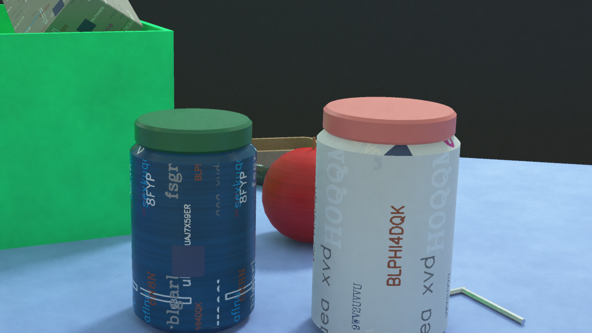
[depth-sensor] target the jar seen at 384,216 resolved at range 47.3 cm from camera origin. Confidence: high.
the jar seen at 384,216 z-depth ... 47.3 cm.
